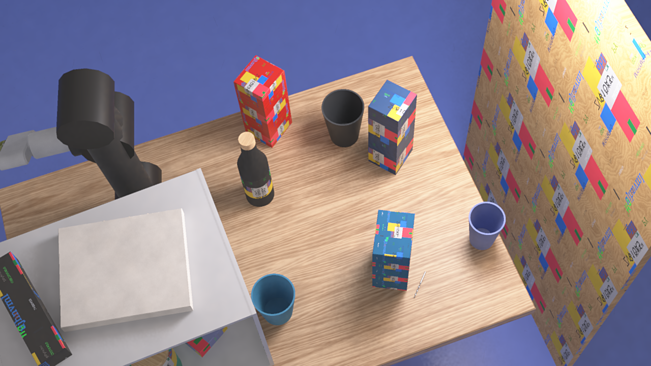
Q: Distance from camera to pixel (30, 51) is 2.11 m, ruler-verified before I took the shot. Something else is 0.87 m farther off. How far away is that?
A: 2.98 m
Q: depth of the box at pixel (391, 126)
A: 1.24 m
